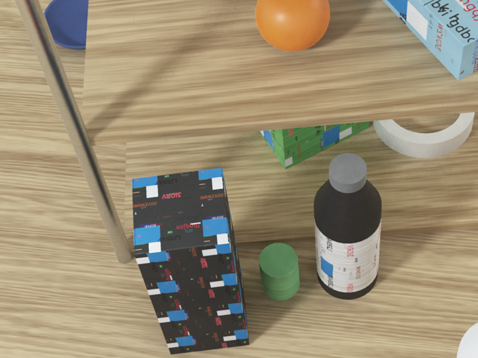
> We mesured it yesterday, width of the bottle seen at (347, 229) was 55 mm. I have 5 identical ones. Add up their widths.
Going by the figure you gave, it's 275 mm.
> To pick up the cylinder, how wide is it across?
34 mm wide.
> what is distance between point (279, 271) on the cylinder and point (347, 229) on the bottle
I get 98 mm.
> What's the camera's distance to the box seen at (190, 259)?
Depth: 748 mm.
